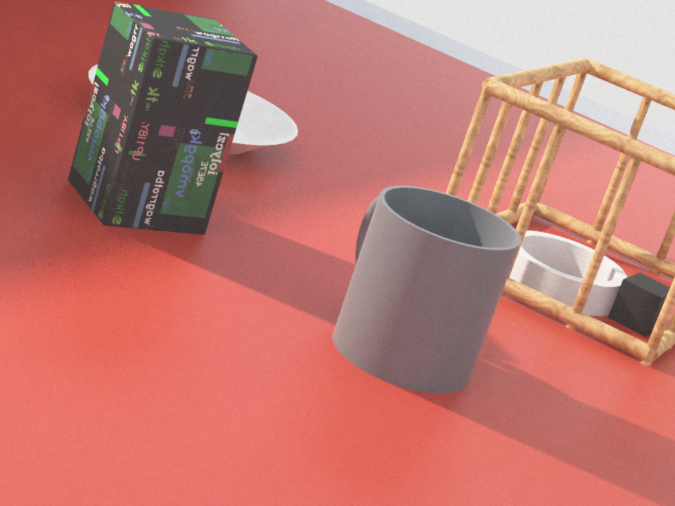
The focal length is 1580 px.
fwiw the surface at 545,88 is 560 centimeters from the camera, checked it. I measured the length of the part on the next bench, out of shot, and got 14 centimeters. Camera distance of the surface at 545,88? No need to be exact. 560 centimeters from the camera.
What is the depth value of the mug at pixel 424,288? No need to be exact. 91 centimeters from the camera.
